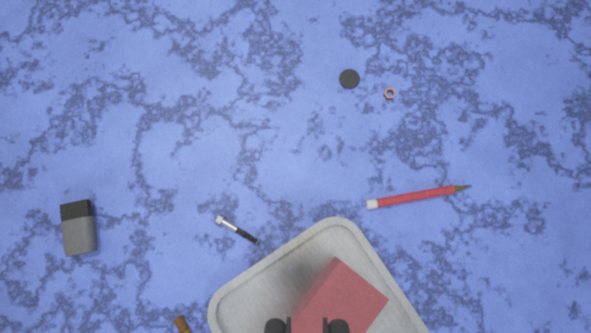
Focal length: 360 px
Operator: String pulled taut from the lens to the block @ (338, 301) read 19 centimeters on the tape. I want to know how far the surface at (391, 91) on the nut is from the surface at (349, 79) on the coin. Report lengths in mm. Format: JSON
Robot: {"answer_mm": 31}
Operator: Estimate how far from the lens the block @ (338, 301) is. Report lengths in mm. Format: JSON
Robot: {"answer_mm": 190}
